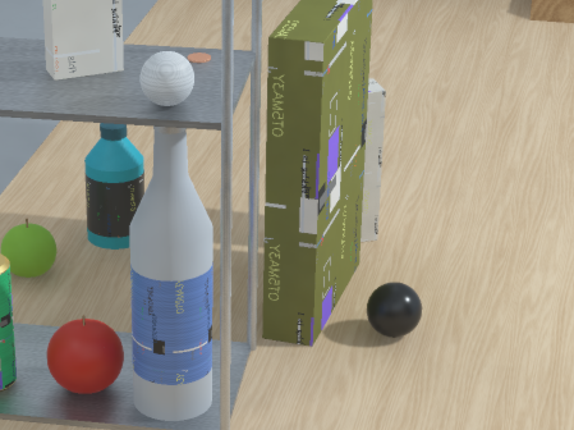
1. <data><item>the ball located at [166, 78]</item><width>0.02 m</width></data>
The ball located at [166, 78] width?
0.02 m
